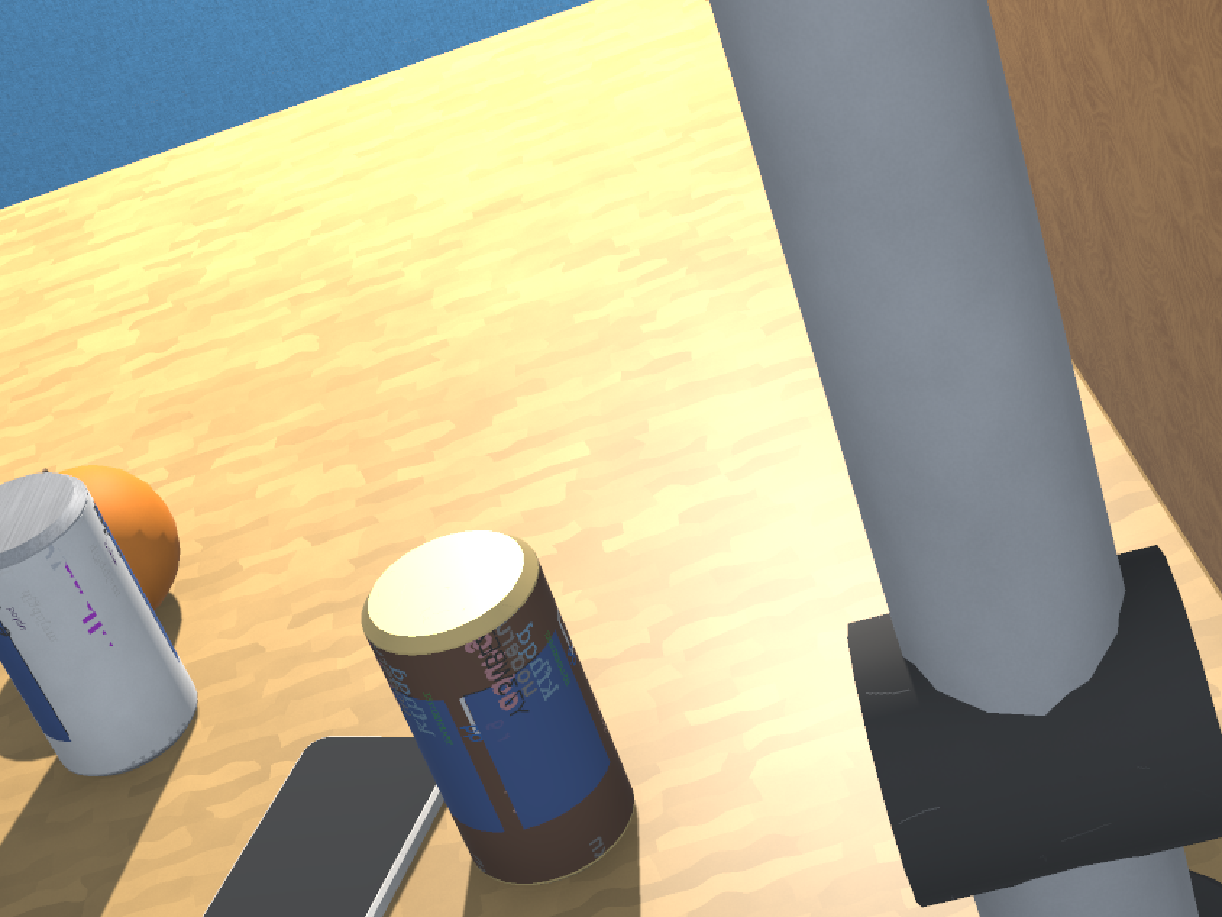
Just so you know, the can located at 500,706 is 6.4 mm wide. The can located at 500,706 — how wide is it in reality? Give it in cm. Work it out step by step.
6.4 mm can't be right, so I'll go by the picture.
Distance ≈ 77.3 cm
Opposite edges: (418, 745), (583, 671)
Size in the image = √((583 - 418)² + (745 - 671)²) = 181 px
Focal length ≈ 2170 px
Physical size = distance × size in the image / focal length = 77.3 × 181 / 2170 = 6.4 cm
